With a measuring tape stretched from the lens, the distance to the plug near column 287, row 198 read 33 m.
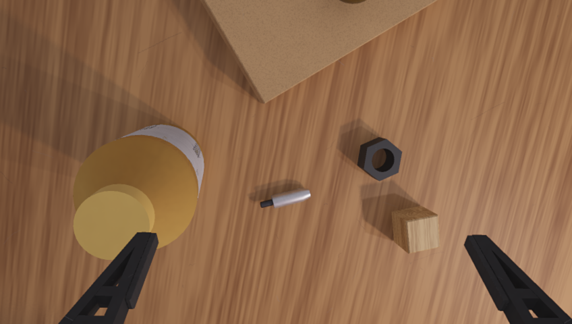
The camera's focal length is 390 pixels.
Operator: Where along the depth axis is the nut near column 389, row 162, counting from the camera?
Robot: Close to 34 cm.
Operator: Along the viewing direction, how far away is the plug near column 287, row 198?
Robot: That 33 m doesn't fit this picture. I'd estimate 32.7 cm.
